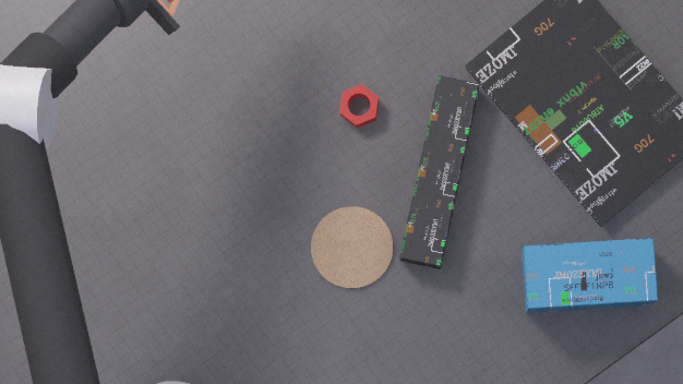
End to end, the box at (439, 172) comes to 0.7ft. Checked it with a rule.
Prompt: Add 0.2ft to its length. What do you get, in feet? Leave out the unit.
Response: 0.9

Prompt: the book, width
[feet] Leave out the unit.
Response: 0.5

